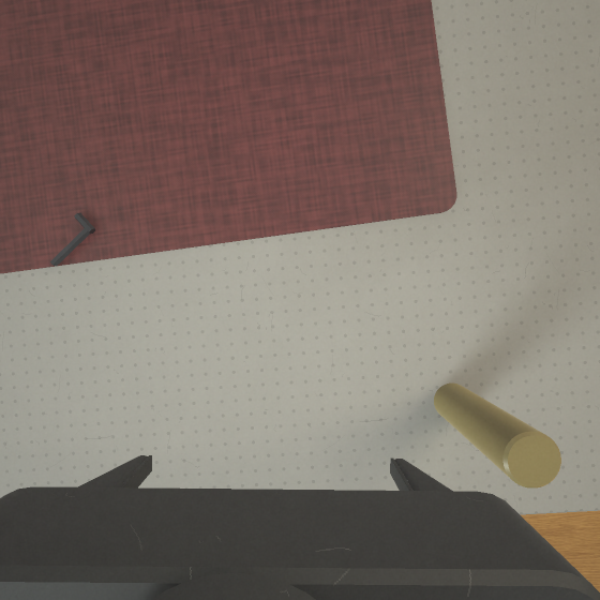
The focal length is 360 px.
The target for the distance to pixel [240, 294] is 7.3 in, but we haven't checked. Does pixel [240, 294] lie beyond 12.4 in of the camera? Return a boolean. false
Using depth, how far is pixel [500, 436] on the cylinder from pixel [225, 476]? ~6.5 in
